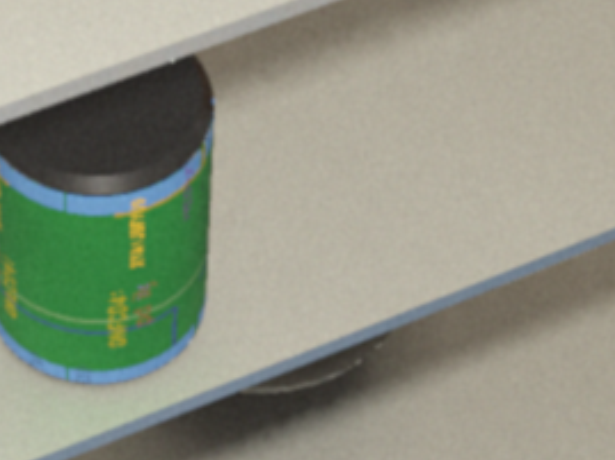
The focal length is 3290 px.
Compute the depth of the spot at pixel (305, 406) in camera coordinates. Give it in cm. 131.9cm
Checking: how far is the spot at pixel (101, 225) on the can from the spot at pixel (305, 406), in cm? 31.2cm
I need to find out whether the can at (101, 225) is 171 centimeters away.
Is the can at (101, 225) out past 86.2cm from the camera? Yes
